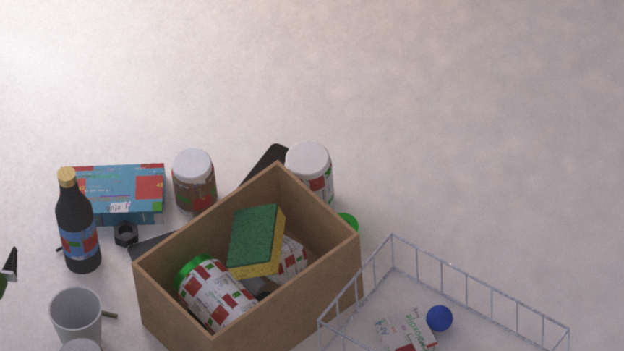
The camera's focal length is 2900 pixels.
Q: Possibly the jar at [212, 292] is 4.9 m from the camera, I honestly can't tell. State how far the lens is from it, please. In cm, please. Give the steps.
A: Physical size ≈ 8.3 cm
Opposite edges: (192, 311), (231, 274)
Size in the image = √((231 - 192)² + (311 - 274)²) = 54 px
Distance = focal length · physical size / size in the image = 2900 · 8.3 / 54 = 445.7 cm
